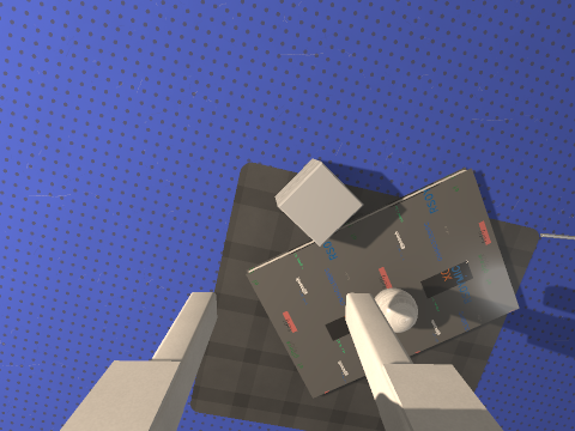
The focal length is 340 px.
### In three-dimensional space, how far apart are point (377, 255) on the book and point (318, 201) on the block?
about 9.7 centimetres

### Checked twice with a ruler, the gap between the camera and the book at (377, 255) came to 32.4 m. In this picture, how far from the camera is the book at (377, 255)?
It looks closer to 32.4 centimetres, so I'd double-check that 32.4 m.

